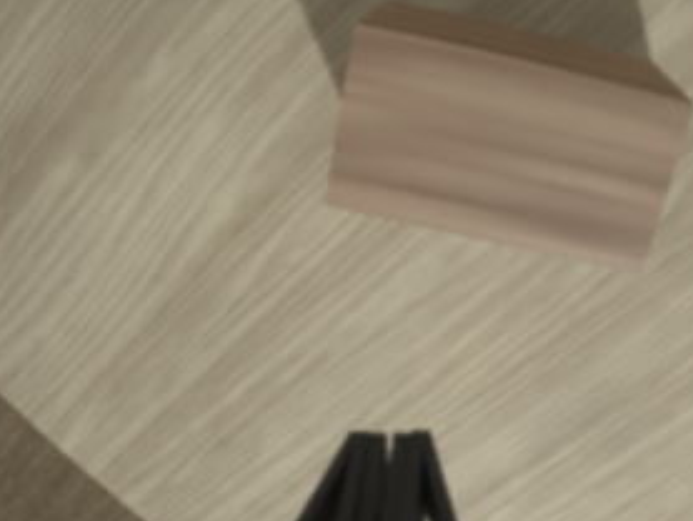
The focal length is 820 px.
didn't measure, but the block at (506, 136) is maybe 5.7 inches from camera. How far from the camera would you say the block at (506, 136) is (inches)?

Its depth is about 5.6 inches.

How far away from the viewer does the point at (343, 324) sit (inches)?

8.4 inches, roughly.

